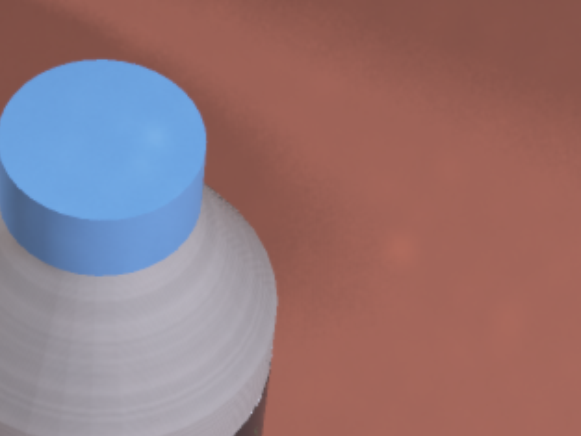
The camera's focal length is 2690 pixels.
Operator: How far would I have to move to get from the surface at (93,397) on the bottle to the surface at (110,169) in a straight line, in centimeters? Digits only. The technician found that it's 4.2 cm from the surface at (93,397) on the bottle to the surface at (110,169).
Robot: 4.2
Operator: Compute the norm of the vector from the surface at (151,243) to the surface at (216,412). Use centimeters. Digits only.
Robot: 3.9
